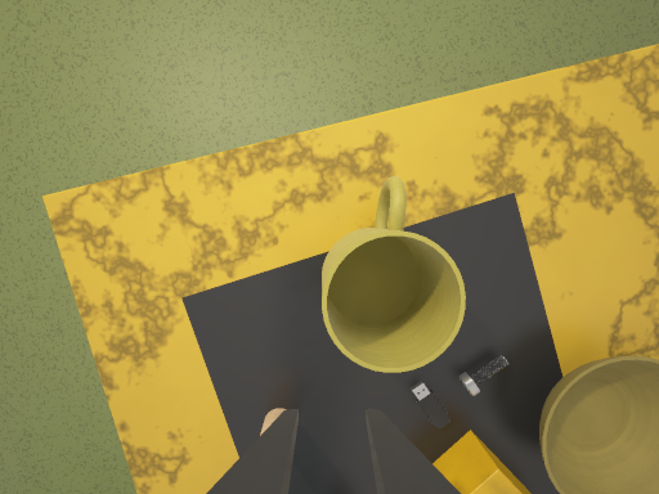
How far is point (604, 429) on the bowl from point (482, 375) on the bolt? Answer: About 13.1 centimetres.
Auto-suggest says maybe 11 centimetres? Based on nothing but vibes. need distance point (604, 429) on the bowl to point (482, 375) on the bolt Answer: About 13.1 centimetres.
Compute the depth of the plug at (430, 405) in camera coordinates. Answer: About 28.9 centimetres.
